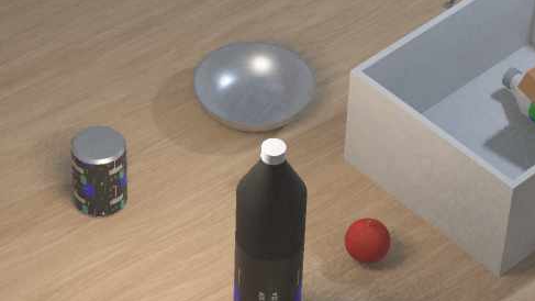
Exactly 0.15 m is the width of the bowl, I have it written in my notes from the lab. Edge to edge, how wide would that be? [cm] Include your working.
True size ≈ 15.0 cm (from the question)
Answer: 15.0 cm
